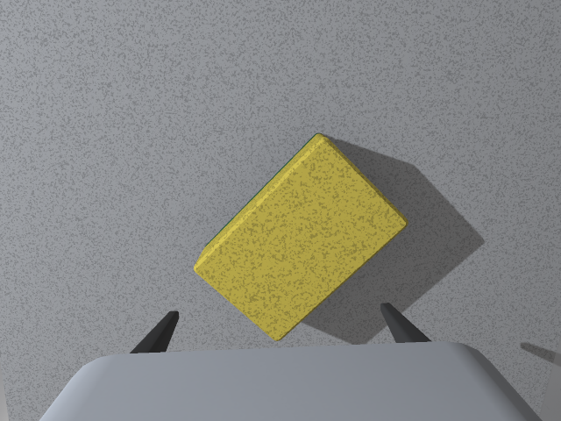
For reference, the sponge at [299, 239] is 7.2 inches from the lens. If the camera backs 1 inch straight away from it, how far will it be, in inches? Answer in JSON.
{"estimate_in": 8.2}
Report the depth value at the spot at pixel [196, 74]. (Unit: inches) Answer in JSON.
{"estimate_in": 7.6}
